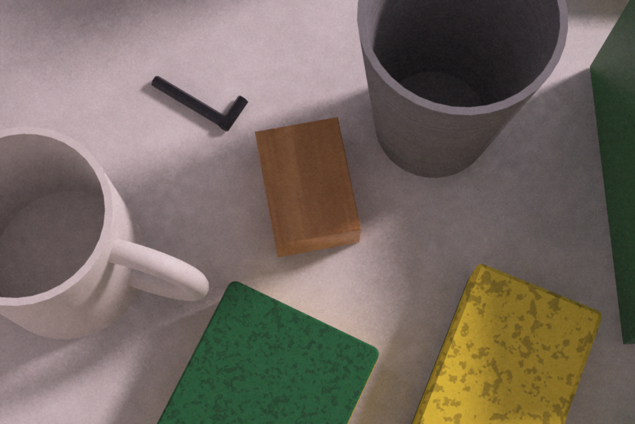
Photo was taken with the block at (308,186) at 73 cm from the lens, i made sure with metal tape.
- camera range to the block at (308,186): 73 cm
